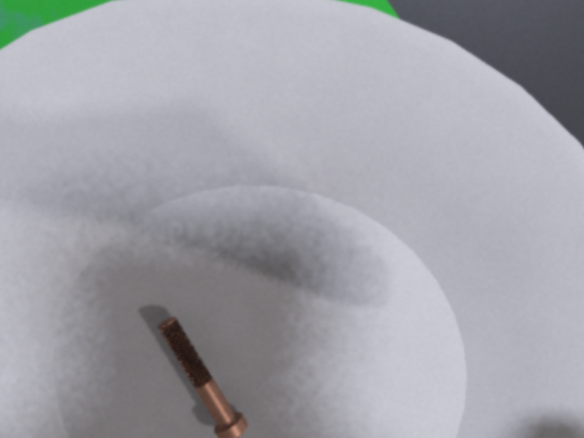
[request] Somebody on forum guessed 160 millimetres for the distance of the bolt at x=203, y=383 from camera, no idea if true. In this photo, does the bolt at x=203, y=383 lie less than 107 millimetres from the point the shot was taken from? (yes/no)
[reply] No
